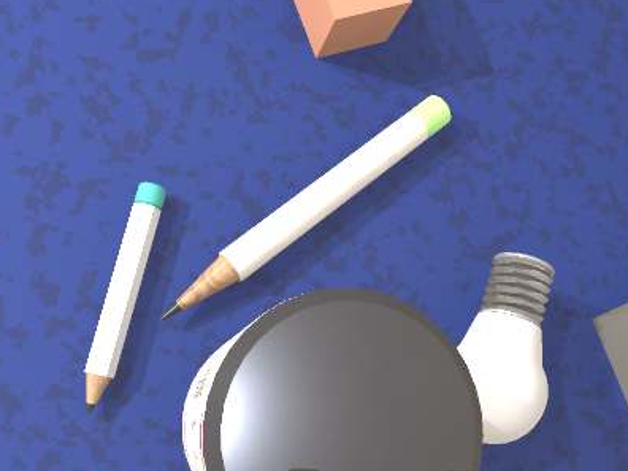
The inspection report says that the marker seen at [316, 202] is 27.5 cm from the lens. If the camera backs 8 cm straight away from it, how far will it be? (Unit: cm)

35.5 cm

